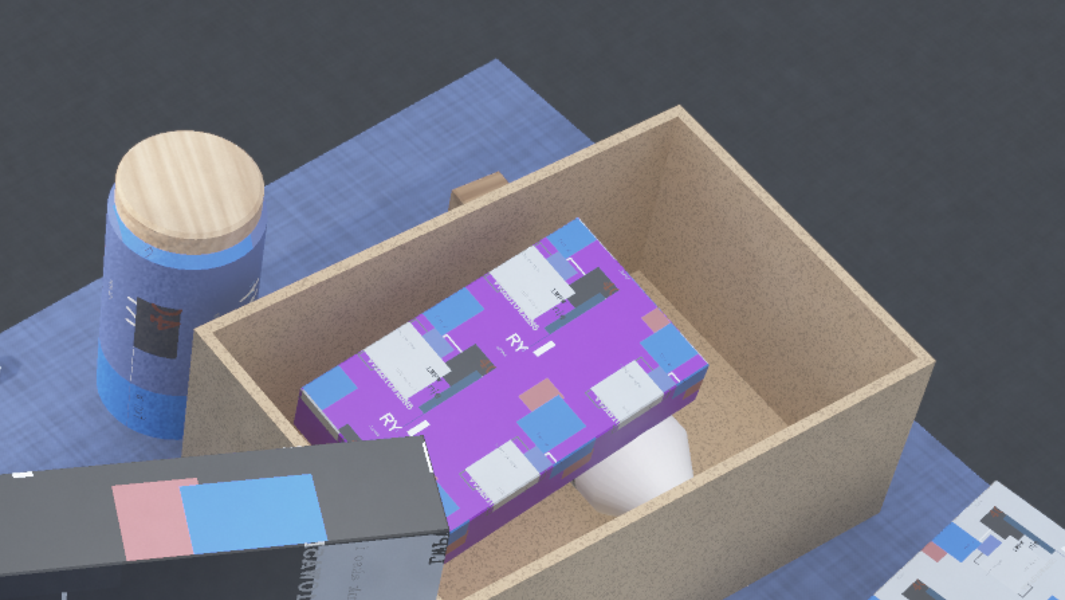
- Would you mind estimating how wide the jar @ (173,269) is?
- 0.07 meters.
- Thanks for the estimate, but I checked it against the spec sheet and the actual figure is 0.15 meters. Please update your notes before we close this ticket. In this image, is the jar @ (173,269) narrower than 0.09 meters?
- Nope.
